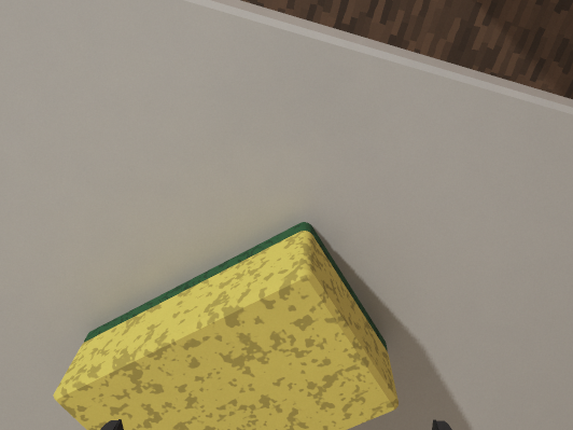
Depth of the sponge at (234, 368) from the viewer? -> 182 mm or so.
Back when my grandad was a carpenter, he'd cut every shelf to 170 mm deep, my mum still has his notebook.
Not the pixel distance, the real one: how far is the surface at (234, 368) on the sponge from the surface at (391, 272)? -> I'd say 70 mm.
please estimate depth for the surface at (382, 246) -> Close to 202 mm.
